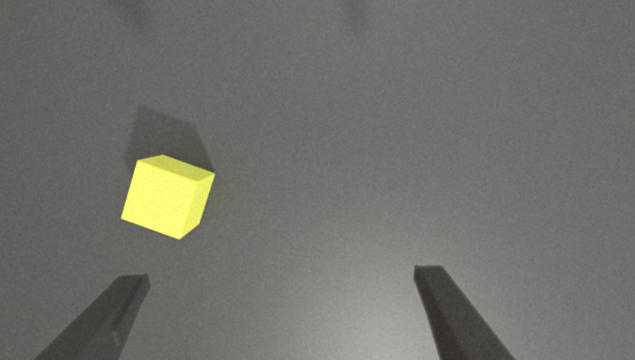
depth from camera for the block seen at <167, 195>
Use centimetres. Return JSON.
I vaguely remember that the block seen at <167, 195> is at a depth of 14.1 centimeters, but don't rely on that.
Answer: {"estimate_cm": 17.2}
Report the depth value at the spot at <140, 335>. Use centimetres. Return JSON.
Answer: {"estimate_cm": 21.3}
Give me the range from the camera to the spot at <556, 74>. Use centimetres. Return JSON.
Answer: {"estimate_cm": 18.4}
